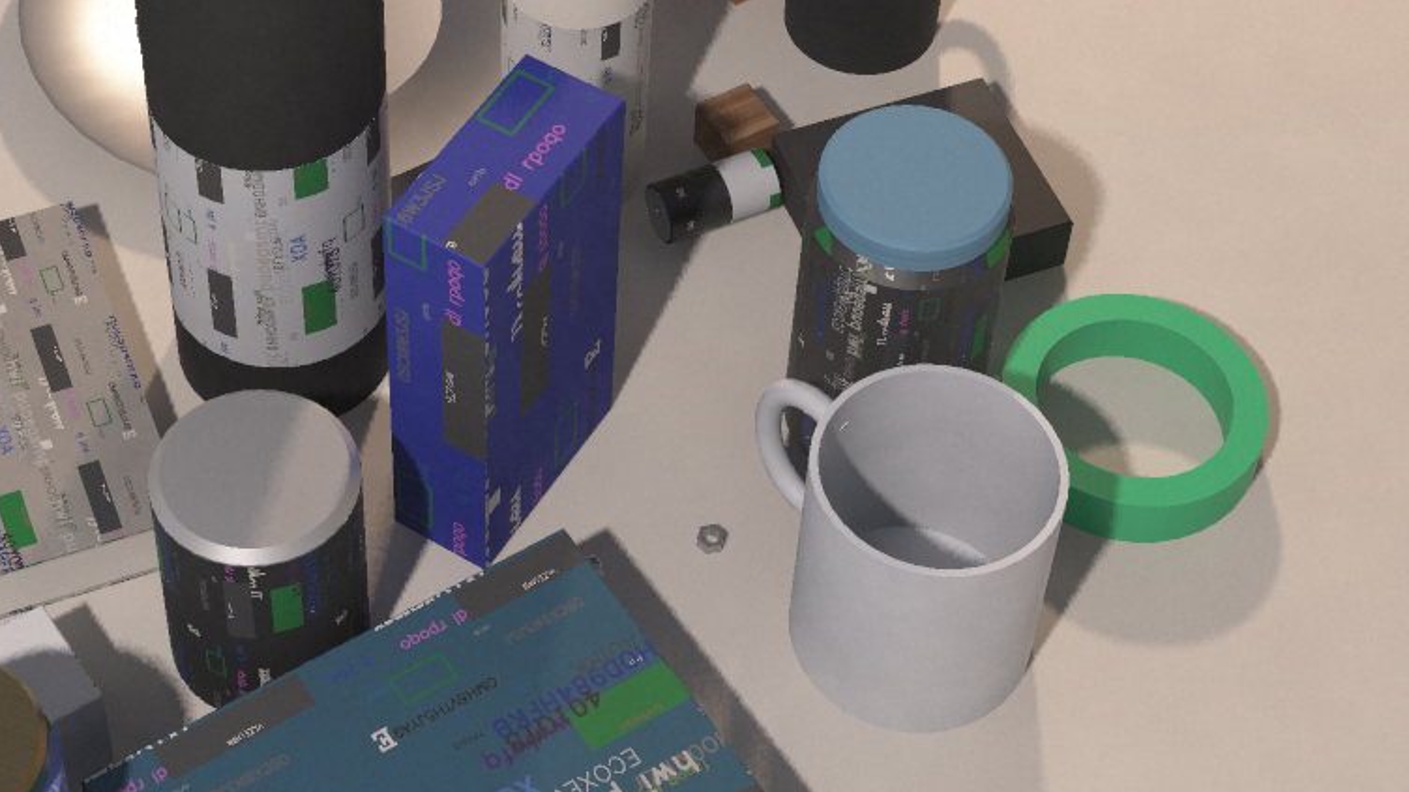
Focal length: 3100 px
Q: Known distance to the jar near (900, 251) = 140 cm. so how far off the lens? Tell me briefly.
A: From what you told me, 140 cm.
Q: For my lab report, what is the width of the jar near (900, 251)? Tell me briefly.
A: 9.2 cm
